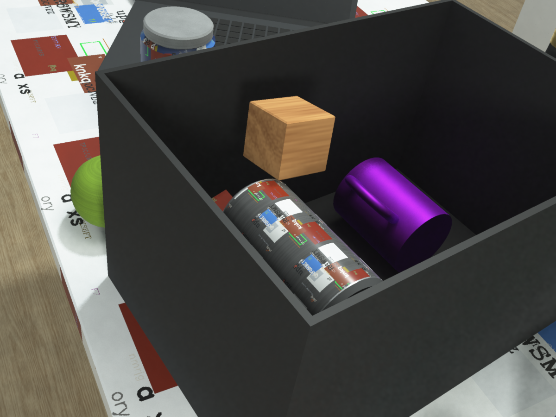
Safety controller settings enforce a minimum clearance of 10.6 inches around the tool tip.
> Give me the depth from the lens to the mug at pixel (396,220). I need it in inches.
24.2 inches.
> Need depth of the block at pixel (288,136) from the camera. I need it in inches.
18.6 inches.
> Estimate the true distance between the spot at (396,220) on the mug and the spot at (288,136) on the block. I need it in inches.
7.4 inches.
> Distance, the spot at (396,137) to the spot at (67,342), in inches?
43.1 inches.
